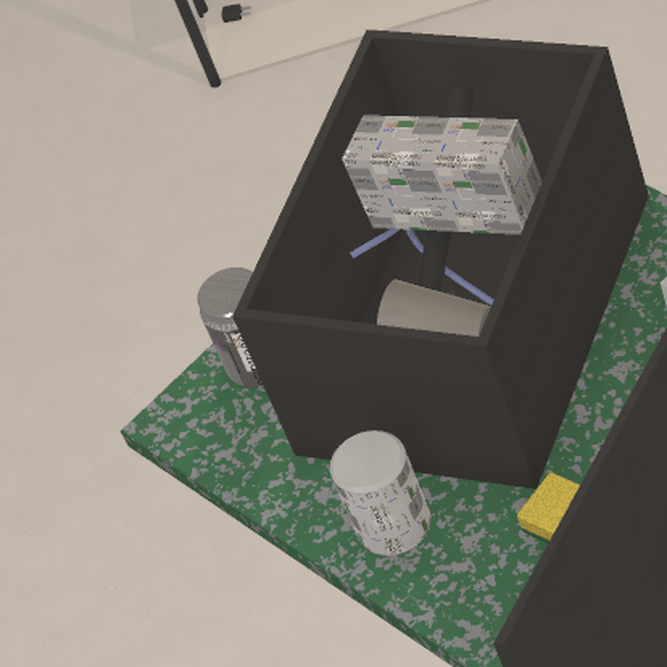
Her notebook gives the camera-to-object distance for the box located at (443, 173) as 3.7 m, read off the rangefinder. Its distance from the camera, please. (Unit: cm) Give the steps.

Distance from the camera = 370.0 cm (from the question)
No estimate is needed, so the answer is 370.0 cm.
